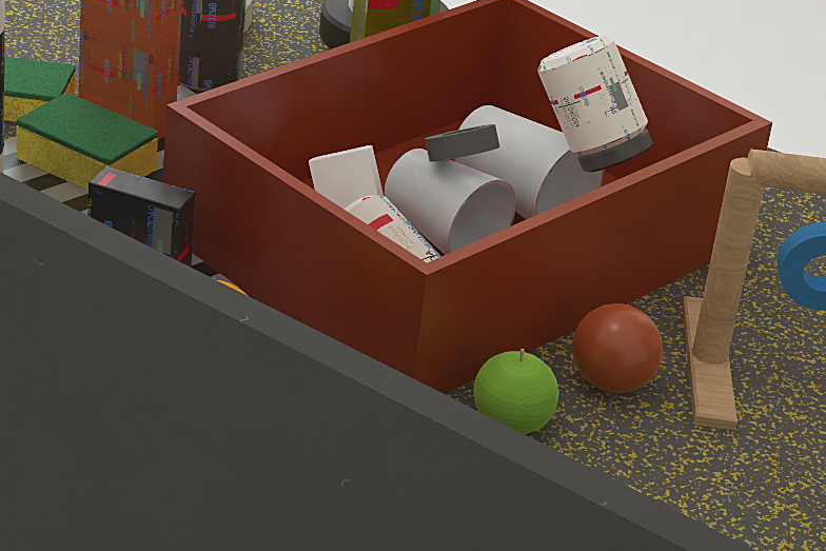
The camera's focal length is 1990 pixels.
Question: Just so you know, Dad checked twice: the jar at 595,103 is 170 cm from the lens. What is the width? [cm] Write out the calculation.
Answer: Depth = 170.0 cm, as given
Edge pixels: (559, 120), (634, 88)
Size in the image = sqrt((634 - 559)^2 + (120 - 88)^2) = 82 px
Physical size = depth * size in the image / focal length = 170.0 * 82 / 1990 = 7.0 cm
